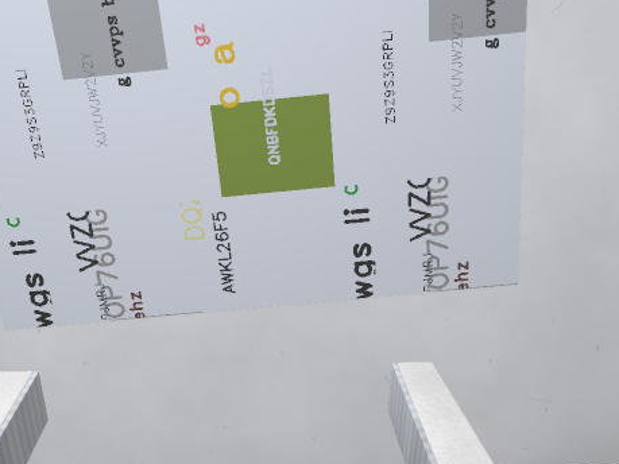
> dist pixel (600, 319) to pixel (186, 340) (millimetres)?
Approximately 240 mm
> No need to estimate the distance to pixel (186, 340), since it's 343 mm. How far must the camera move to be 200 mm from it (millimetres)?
143 mm
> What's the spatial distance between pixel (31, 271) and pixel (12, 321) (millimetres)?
Approximately 36 mm
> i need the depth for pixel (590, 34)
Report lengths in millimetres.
Approximately 307 mm
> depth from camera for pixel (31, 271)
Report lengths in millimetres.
Approximately 325 mm
